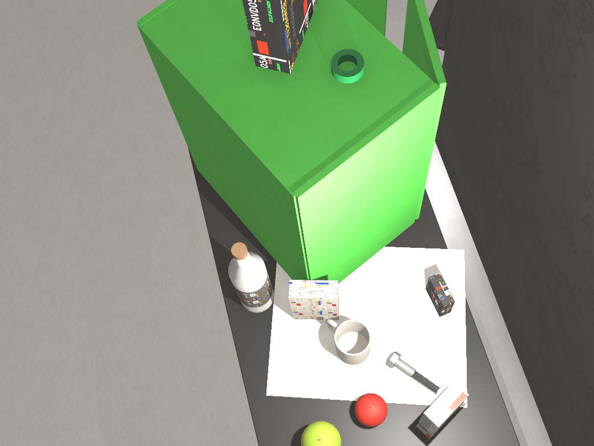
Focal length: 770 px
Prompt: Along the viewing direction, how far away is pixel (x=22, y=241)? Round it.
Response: 2.8 m

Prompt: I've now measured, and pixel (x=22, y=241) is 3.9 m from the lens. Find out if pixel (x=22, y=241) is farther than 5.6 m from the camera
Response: no

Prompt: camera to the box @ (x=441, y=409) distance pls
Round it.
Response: 2 m

